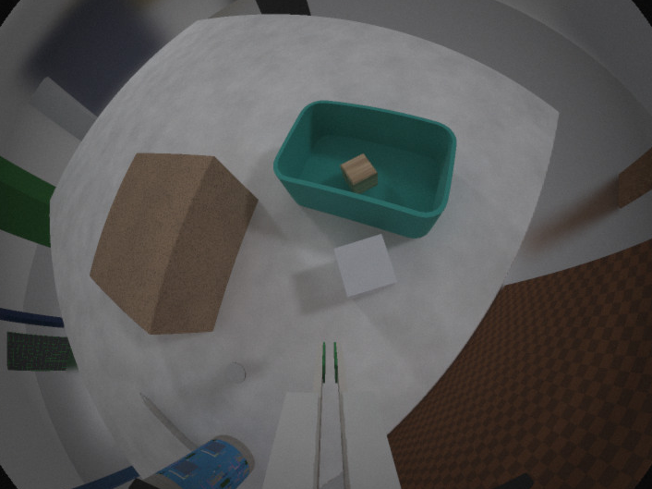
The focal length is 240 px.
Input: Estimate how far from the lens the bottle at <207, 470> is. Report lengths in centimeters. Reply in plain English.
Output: The distance between the lens and the bottle at <207, 470> is 13.6 cm.
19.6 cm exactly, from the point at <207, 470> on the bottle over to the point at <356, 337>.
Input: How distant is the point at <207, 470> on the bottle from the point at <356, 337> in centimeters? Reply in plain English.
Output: The point at <207, 470> on the bottle and the point at <356, 337> are 19.6 cm apart.
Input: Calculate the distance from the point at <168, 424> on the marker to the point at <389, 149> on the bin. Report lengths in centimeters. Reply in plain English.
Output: The point at <168, 424> on the marker and the point at <389, 149> on the bin are 44 cm apart.
